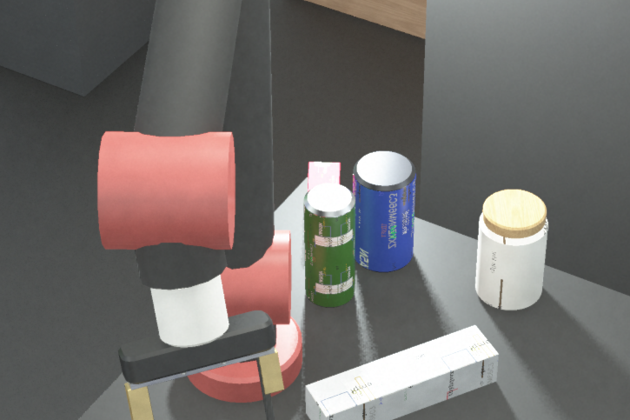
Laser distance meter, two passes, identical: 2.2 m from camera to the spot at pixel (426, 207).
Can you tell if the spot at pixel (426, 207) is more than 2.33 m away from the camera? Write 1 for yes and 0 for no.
0
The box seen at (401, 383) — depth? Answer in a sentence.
That's 1.59 m.
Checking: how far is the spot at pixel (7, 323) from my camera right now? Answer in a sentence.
The camera is 2.61 m from the spot at pixel (7, 323).
